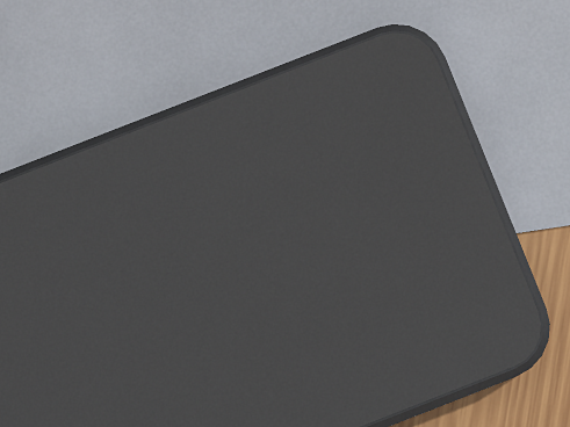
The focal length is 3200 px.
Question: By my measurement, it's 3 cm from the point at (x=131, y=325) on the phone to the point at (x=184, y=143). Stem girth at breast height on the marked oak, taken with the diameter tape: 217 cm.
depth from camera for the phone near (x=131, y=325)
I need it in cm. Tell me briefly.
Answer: 50 cm.

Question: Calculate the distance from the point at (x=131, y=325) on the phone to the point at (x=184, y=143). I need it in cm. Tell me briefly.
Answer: 3 cm, as you mentioned.

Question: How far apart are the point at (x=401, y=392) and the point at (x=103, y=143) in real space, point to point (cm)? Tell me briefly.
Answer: 6 cm

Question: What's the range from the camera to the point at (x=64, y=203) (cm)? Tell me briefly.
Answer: 50 cm.

